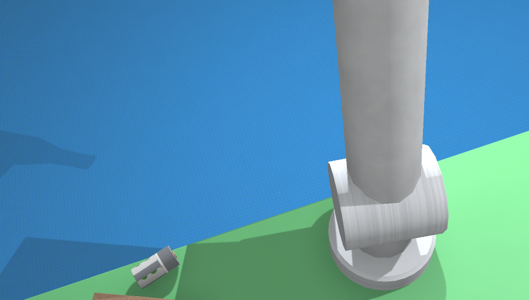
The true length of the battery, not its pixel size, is 0.051 meters.
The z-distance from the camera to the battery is 0.615 meters.
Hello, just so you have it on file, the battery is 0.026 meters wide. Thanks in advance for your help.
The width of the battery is 0.026 meters.
